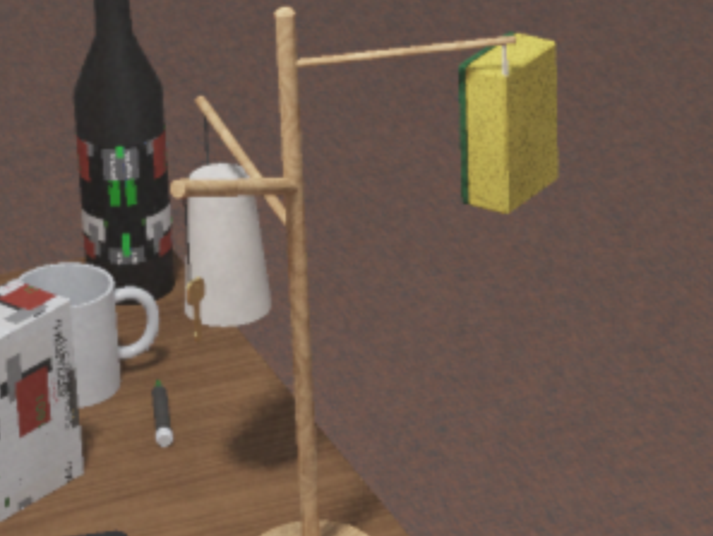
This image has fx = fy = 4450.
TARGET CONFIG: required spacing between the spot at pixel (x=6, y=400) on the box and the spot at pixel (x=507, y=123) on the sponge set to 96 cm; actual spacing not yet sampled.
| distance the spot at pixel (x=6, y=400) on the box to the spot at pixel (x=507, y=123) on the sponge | 49 cm |
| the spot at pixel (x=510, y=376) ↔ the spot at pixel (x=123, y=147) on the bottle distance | 139 cm |
